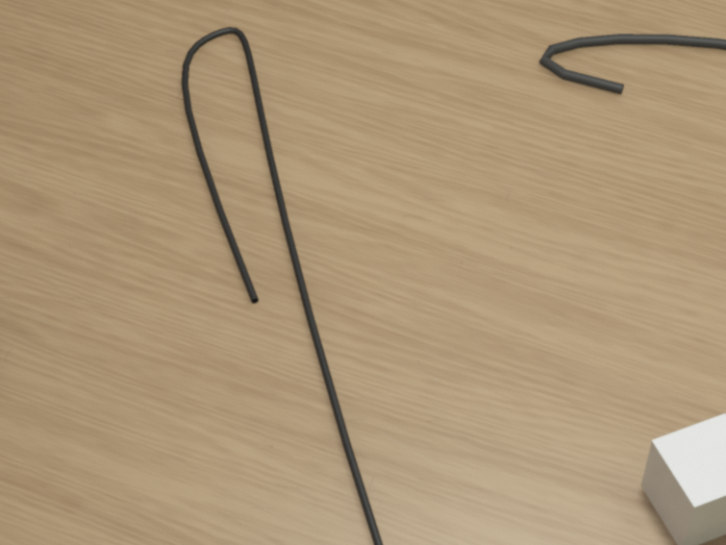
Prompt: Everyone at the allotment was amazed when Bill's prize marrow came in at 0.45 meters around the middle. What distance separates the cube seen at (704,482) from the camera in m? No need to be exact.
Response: 0.68

